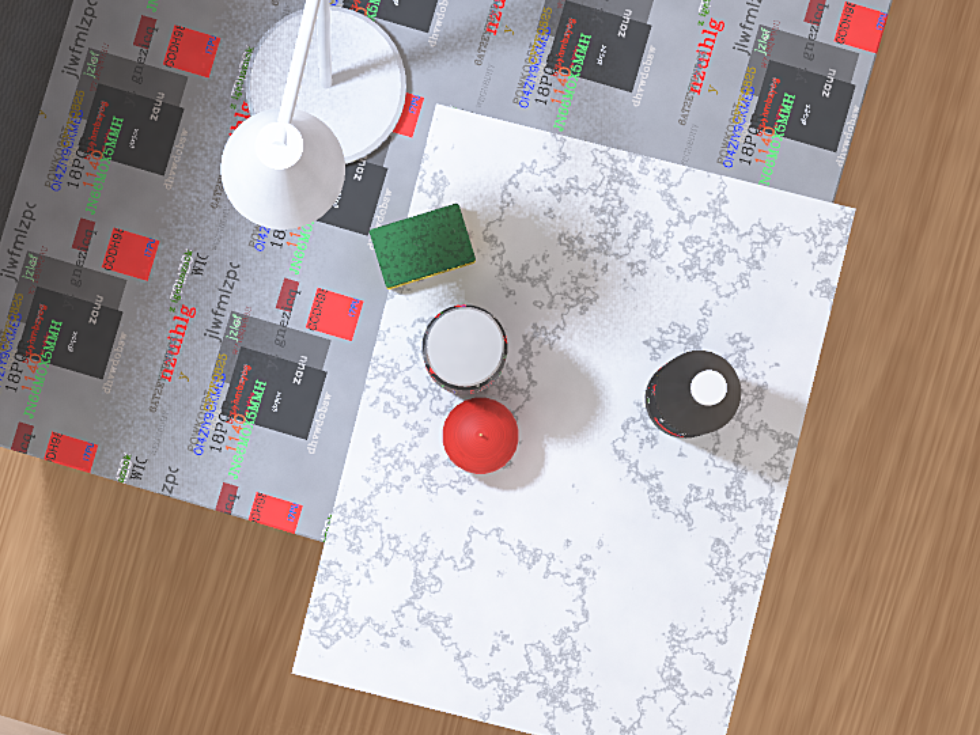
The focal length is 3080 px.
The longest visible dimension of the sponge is 0.09 metres.
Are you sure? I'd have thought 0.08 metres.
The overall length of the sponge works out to 0.09 metres.
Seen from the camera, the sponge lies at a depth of 2.94 metres.
